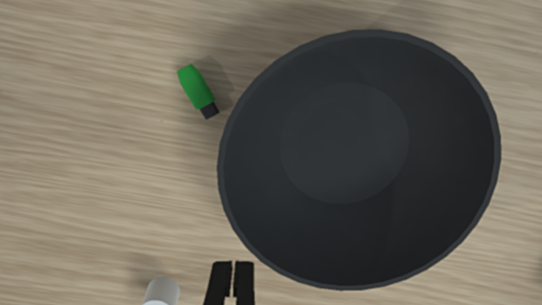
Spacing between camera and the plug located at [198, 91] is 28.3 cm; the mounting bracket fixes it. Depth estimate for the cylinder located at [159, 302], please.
31.9 cm

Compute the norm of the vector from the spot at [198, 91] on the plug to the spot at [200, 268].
13.8 cm

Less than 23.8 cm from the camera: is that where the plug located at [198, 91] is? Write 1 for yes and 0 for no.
0

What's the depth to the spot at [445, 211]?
28.8 cm

